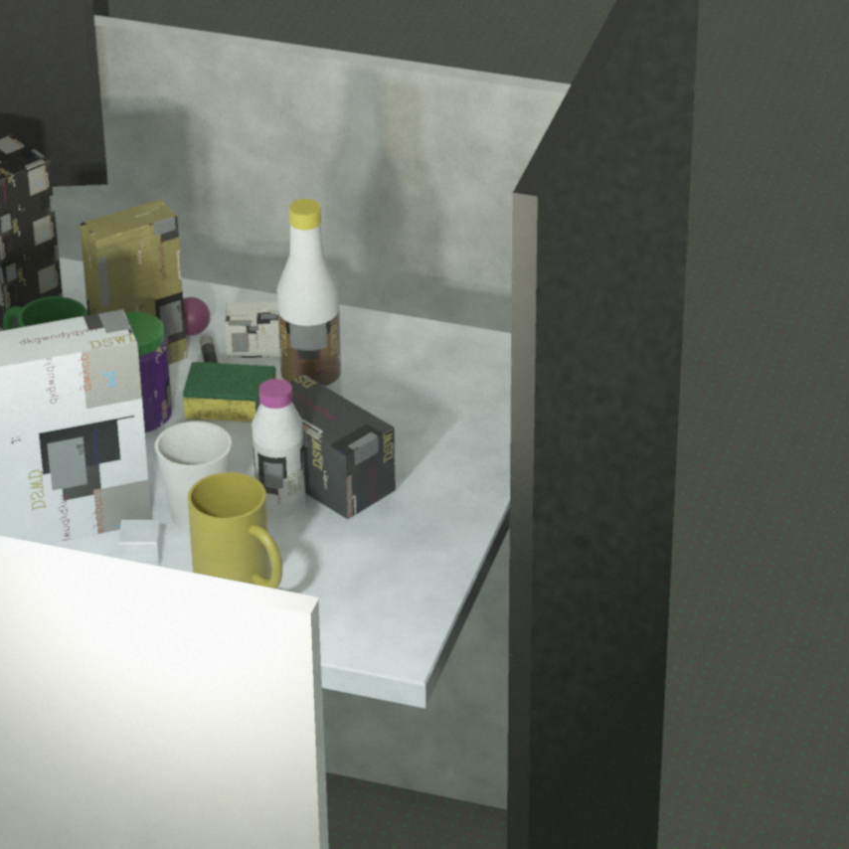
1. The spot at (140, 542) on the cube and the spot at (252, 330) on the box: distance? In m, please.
0.35 m.
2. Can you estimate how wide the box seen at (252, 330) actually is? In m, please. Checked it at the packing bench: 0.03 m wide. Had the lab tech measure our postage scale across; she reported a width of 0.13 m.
0.03 m.
